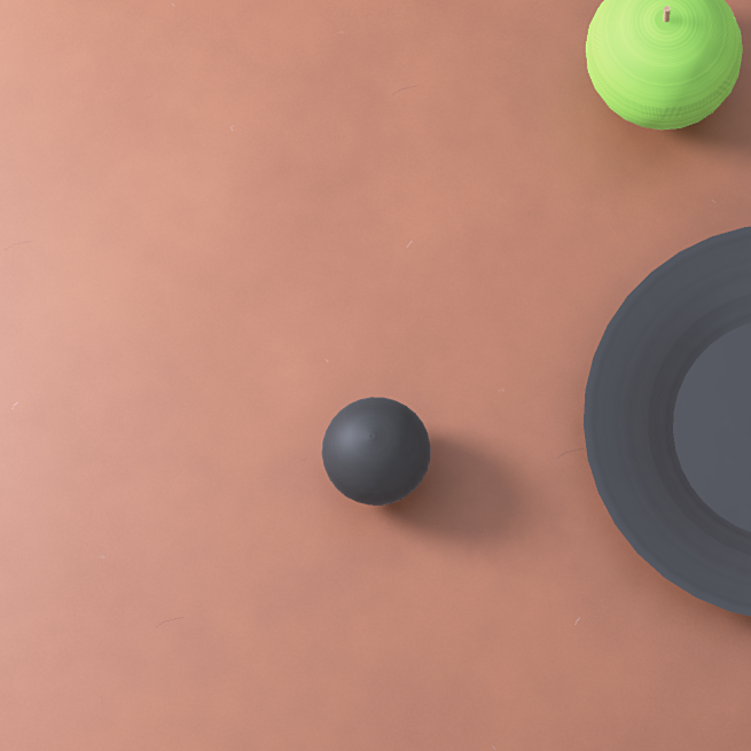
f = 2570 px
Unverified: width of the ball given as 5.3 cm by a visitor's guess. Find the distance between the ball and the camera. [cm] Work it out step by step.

Real size ≈ 4.2 cm
Opposite edges: (322, 451), (430, 451)
Size in pixels = 430 − 322 = 108 px
Distance = focal length × real size ÷ size in pixels = 2570 × 4.2 ÷ 108 = 99.9 cm
